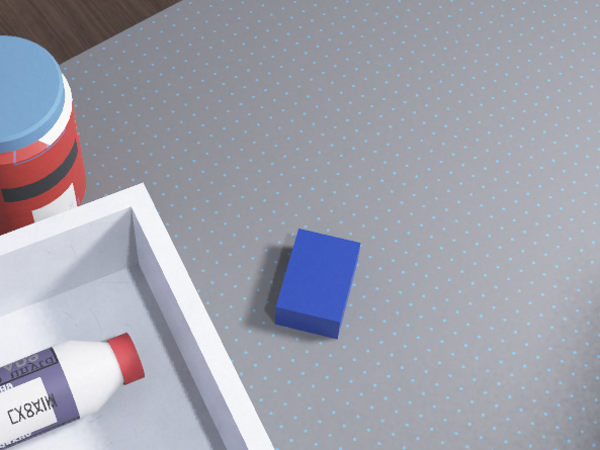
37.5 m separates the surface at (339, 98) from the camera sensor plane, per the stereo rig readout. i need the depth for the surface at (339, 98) Roughly 37.5 inches. The 37.5 m figure must have the wrong number or unit.
